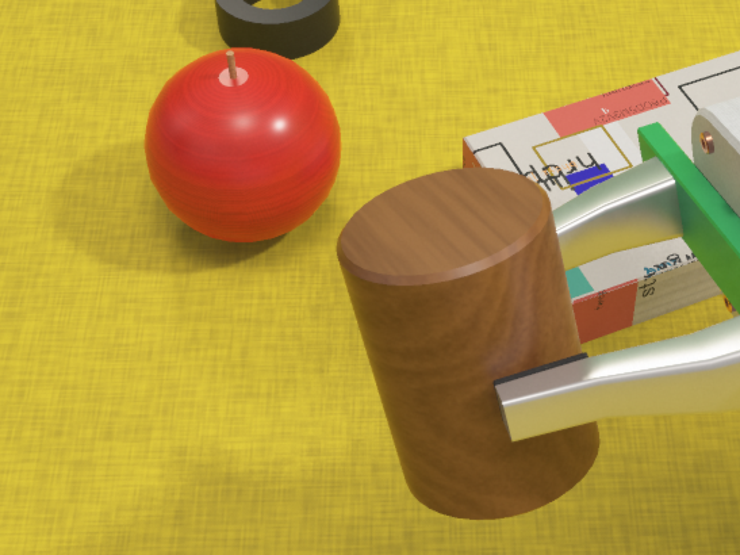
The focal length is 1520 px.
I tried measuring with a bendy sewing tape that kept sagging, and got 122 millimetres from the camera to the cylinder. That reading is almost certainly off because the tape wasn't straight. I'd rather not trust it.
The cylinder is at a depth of 293 millimetres.
